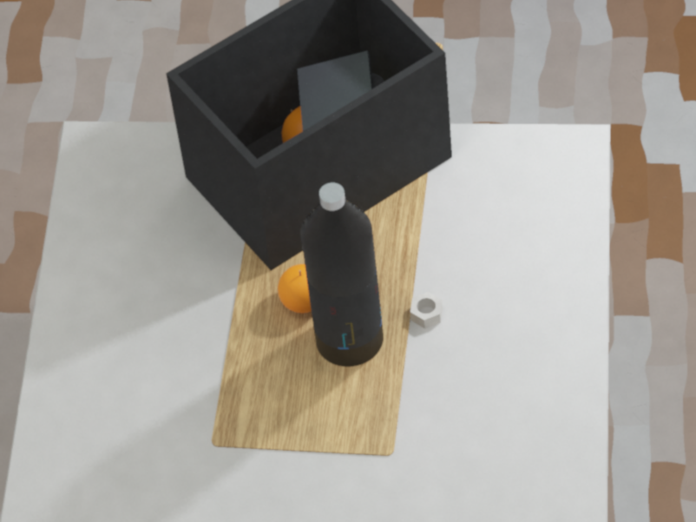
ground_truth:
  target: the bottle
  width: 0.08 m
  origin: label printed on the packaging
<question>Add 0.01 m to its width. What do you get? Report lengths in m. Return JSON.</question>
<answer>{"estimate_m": 0.09}</answer>
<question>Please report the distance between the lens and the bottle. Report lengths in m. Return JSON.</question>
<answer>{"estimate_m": 3.23}</answer>
